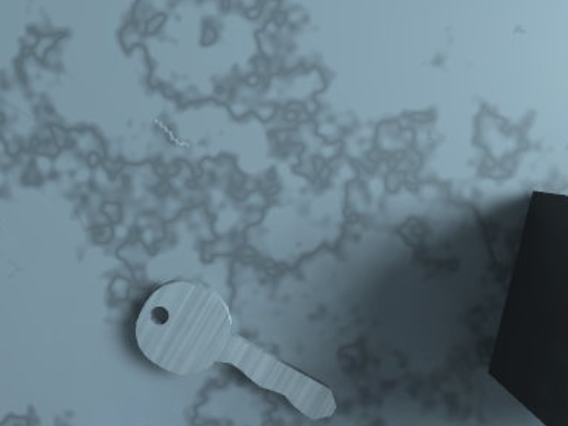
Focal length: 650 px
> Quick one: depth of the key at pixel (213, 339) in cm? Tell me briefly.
The key at pixel (213, 339) sits 14 cm from the camera.
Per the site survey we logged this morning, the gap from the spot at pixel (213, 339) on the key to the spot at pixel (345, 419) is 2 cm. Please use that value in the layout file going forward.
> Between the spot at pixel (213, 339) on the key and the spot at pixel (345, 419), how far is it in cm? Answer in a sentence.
The segment joining the spot at pixel (213, 339) on the key and the spot at pixel (345, 419) has a length of 2 cm.
